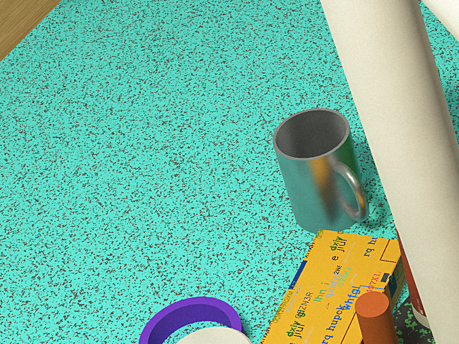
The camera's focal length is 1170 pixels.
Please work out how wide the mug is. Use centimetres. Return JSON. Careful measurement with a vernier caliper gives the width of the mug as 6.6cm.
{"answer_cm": 6.6}
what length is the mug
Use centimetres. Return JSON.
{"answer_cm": 11}
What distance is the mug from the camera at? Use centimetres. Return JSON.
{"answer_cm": 100.1}
